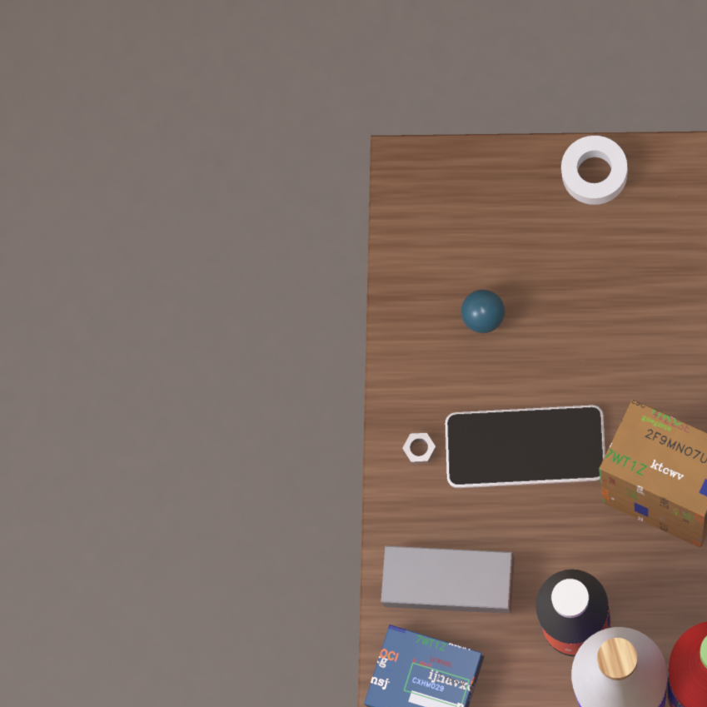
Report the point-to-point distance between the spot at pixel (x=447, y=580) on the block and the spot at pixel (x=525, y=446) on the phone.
0.14 m
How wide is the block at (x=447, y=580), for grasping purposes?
It measures about 0.05 m.
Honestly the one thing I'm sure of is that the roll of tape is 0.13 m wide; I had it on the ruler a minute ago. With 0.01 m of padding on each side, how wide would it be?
It works out to 0.15 m.
